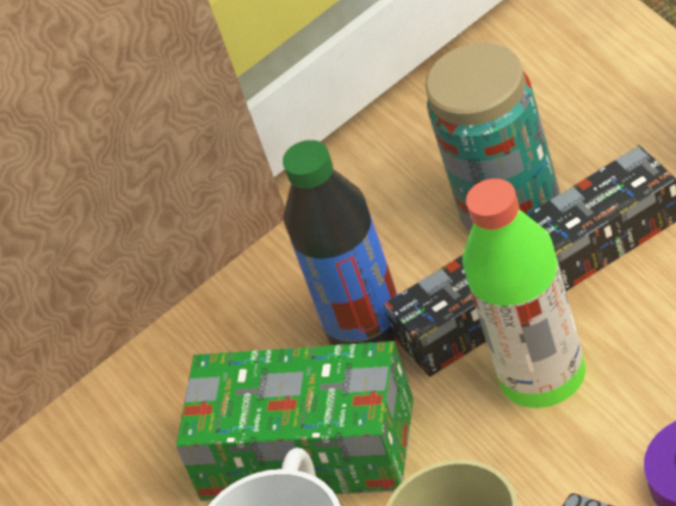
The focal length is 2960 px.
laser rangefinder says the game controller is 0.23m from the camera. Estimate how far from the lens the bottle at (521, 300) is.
1.83m.
